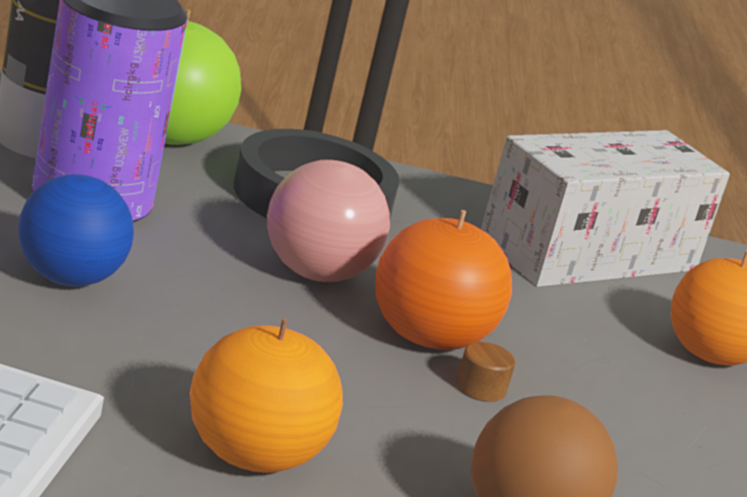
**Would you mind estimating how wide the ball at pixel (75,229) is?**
0.055 meters

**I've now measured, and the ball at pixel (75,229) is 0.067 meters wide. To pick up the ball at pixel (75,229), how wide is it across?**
0.067 meters

